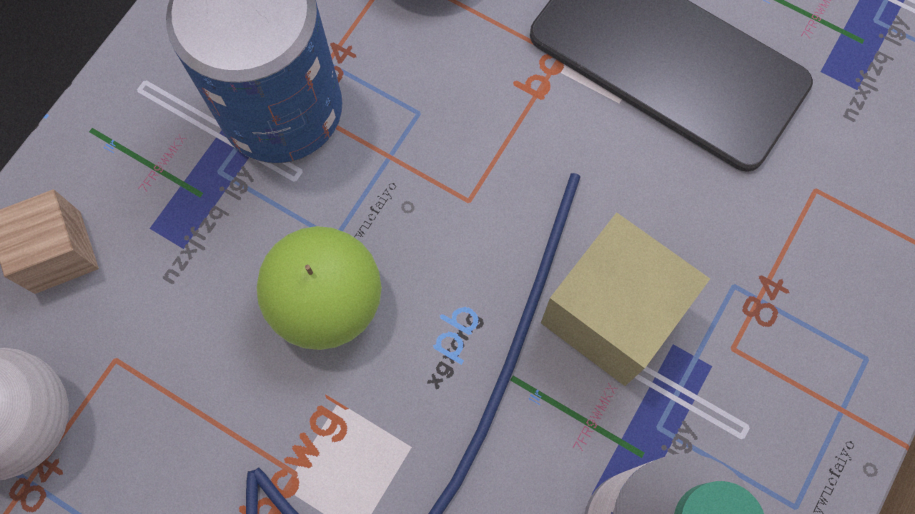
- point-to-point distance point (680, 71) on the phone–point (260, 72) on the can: 10 in
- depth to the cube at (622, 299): 18.1 in
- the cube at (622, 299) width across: 2.3 in
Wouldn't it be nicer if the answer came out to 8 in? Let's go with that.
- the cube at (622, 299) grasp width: 2.3 in
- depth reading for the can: 17.4 in
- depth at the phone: 21.7 in
